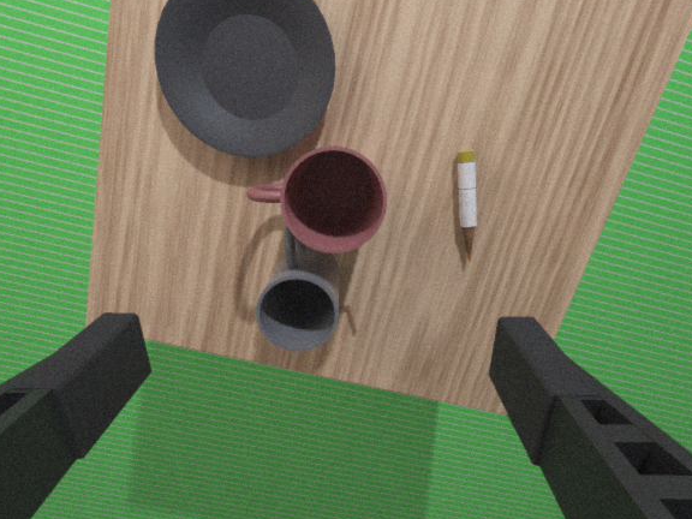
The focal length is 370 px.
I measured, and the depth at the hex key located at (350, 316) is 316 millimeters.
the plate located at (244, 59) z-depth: 260 millimeters
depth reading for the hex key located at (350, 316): 316 millimeters
